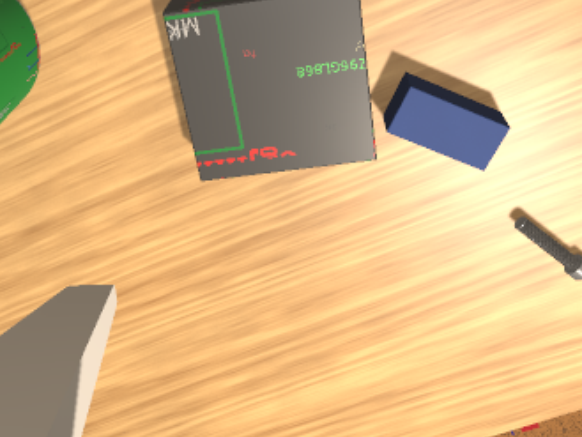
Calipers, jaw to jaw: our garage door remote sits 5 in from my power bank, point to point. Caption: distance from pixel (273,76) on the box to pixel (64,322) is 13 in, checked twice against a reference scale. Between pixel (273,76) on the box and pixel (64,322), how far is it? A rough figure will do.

13 in

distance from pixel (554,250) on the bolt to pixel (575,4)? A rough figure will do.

7 in

